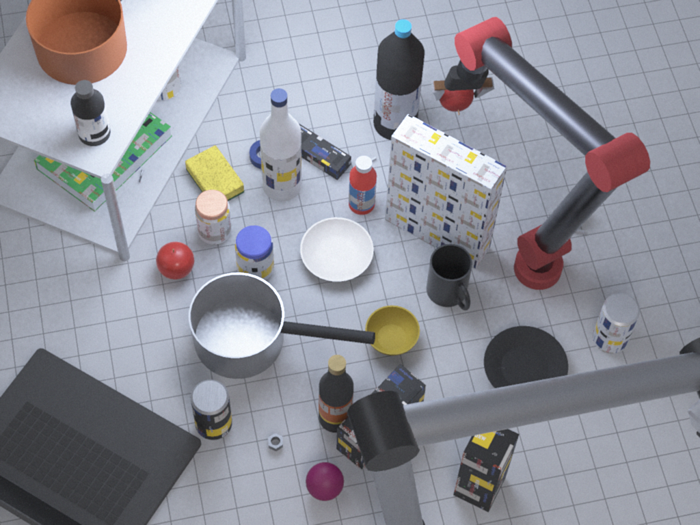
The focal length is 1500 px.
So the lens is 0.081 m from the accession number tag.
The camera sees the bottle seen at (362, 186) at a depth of 2.8 m.
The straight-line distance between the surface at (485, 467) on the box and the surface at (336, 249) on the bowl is 0.6 m.
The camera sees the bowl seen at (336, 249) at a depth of 2.8 m.
